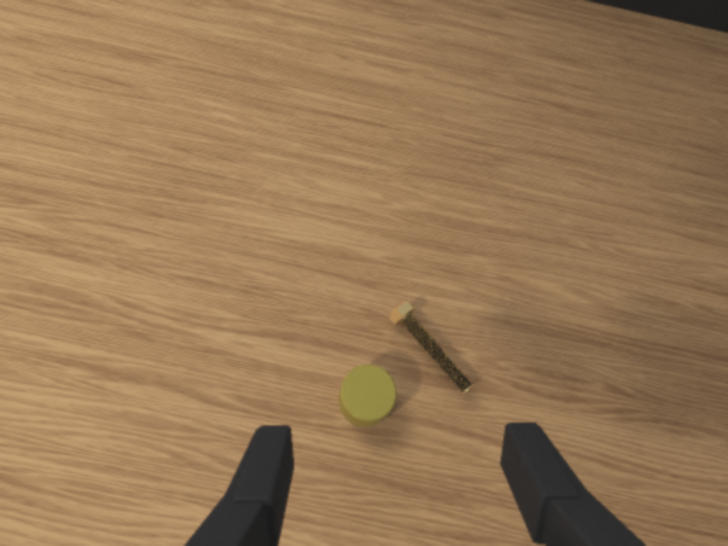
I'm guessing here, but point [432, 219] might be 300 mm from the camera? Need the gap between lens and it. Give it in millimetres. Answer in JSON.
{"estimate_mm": 359}
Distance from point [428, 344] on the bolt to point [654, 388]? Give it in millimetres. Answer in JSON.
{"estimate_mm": 183}
